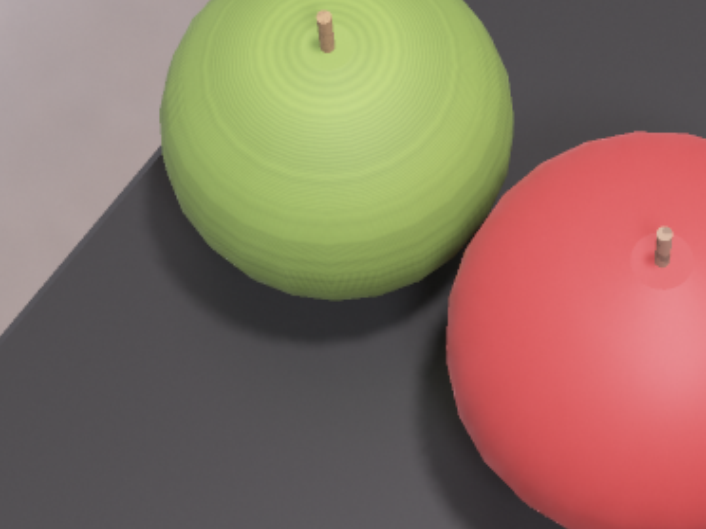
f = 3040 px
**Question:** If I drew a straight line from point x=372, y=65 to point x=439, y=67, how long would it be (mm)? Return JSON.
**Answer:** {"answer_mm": 12}

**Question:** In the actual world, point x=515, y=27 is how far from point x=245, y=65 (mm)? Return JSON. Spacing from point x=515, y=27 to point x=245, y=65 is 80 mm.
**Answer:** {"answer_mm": 80}

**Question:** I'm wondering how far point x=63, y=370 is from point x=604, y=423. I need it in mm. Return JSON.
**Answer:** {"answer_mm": 115}

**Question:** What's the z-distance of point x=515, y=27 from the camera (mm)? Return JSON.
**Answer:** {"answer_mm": 574}

